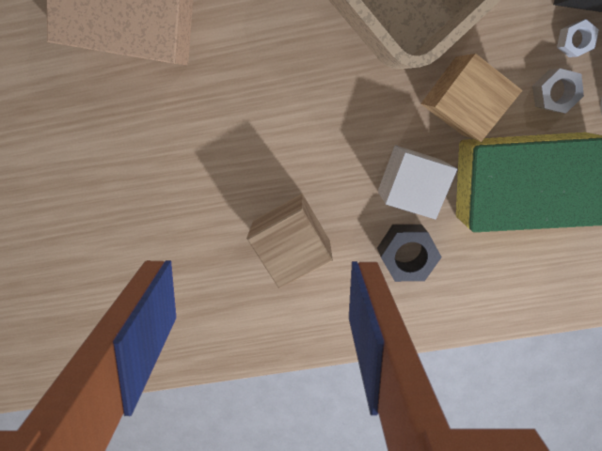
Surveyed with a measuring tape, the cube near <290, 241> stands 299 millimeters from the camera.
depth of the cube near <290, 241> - 299 millimeters
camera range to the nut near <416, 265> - 338 millimeters
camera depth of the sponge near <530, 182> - 293 millimeters
